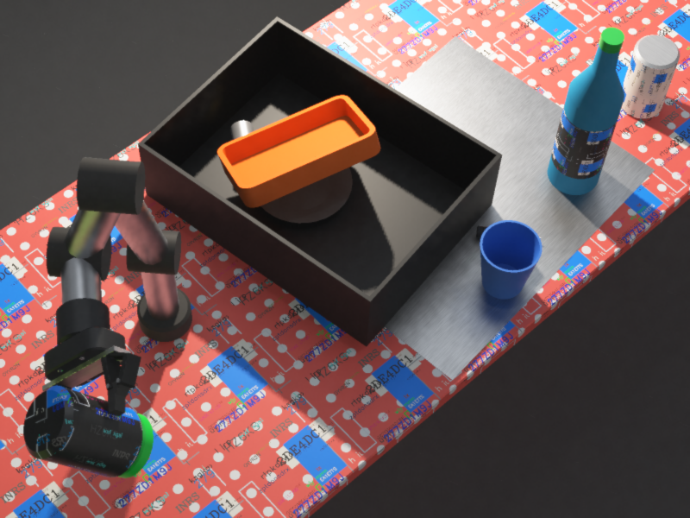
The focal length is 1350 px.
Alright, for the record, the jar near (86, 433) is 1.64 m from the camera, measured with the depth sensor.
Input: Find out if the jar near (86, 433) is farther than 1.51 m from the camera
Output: yep
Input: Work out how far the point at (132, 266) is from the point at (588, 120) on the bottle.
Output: approximately 0.8 m
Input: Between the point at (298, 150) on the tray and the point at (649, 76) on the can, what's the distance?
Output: approximately 0.65 m
